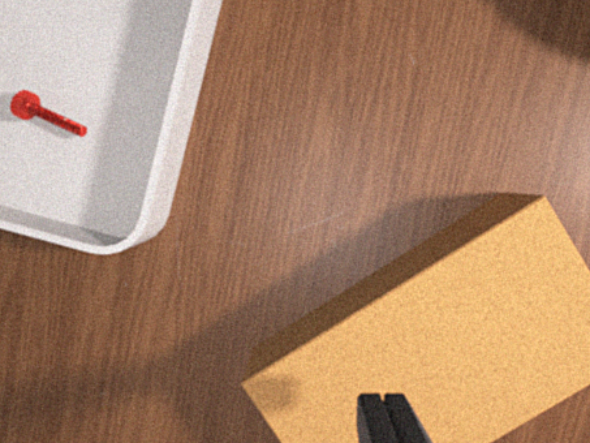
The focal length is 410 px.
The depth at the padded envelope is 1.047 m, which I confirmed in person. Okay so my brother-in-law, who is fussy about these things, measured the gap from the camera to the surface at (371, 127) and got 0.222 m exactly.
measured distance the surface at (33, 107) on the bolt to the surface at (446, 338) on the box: 0.235 m.
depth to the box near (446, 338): 0.19 m.
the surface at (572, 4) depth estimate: 0.211 m.
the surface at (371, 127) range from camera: 0.222 m.
